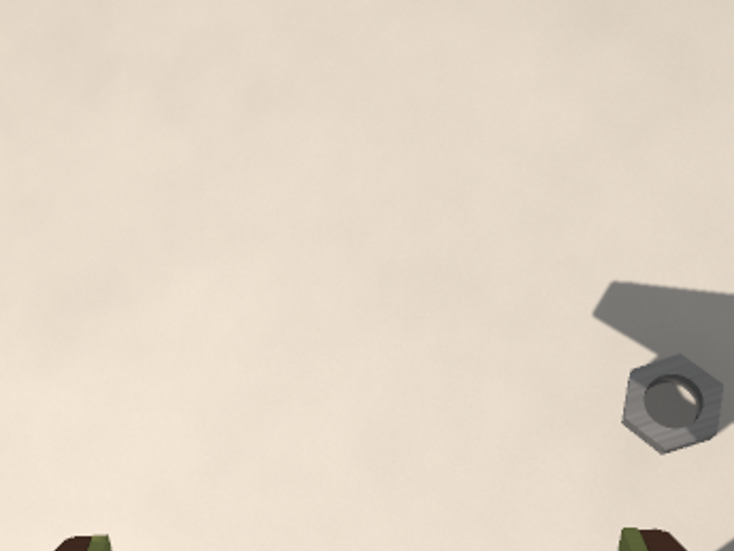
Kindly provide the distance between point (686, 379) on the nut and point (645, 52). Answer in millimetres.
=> 91 mm
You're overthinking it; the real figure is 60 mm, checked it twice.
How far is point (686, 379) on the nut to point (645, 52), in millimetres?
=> 60 mm
